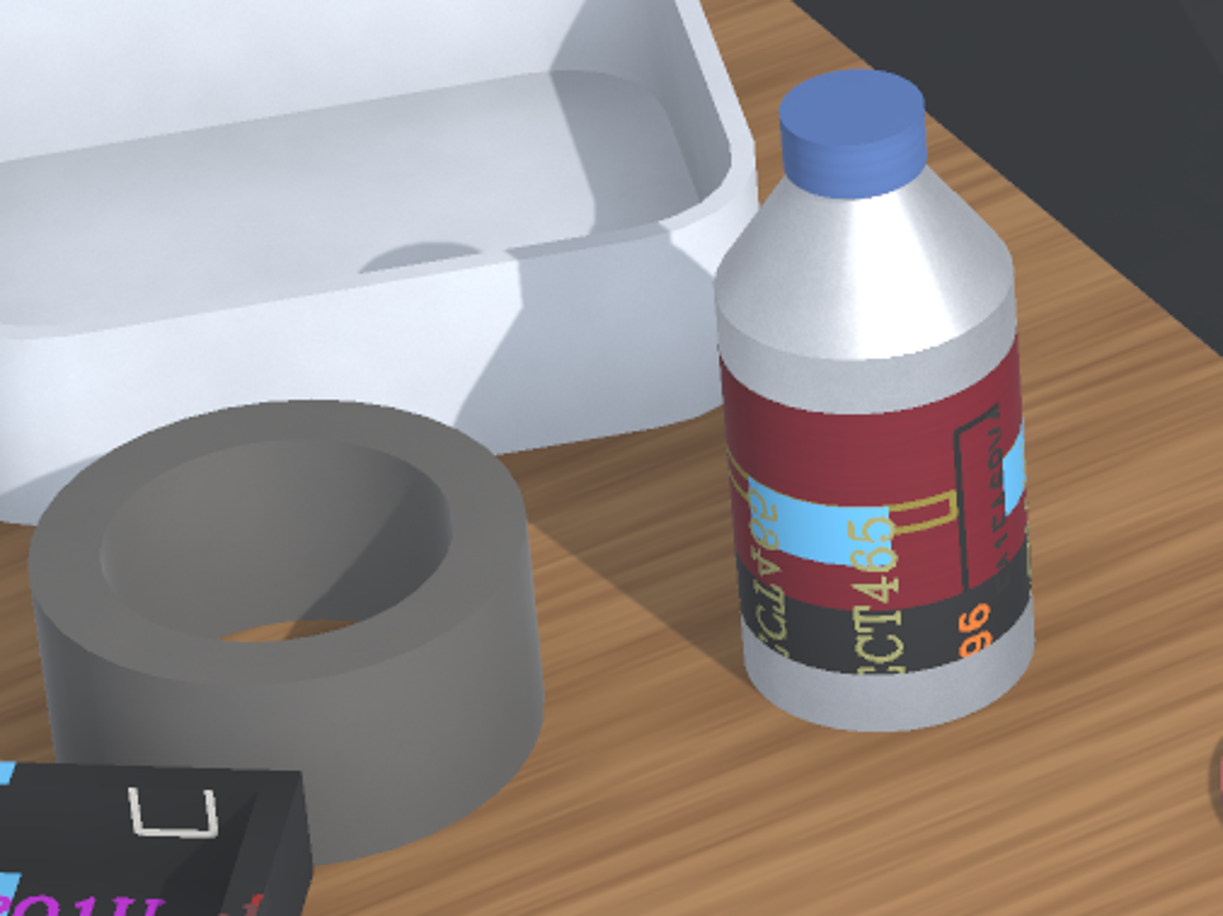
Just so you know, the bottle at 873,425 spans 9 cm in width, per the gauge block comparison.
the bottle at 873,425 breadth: 9 cm
